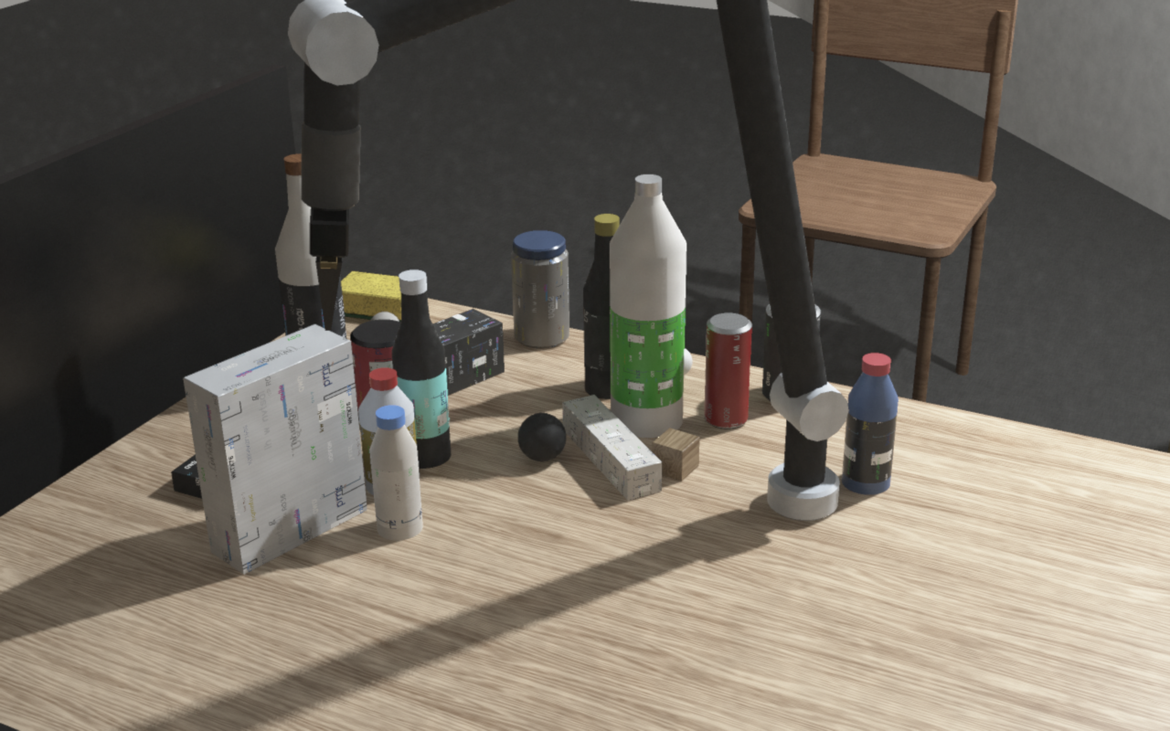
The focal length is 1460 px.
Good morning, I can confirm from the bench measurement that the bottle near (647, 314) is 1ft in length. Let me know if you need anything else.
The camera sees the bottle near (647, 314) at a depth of 5ft.
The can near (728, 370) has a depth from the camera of 5ft.
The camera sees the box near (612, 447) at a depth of 5ft.
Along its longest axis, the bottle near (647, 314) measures 1ft.
